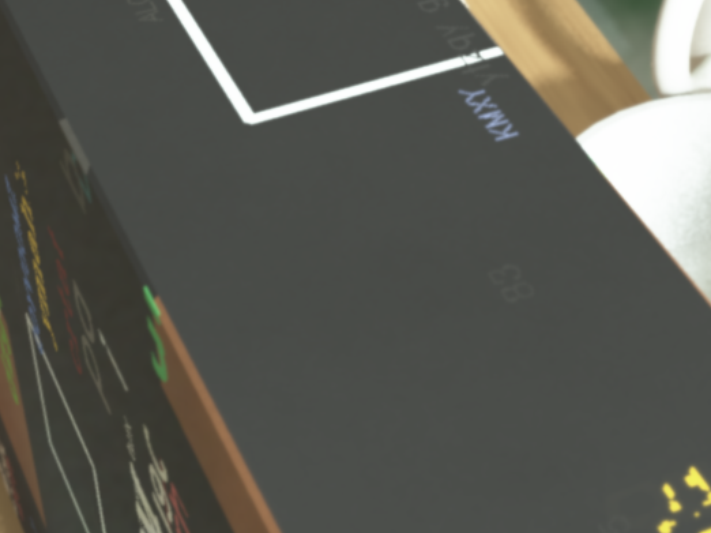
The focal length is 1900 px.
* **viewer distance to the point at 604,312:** 21 cm
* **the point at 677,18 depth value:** 51 cm
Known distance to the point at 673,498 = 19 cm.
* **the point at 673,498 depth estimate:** 19 cm
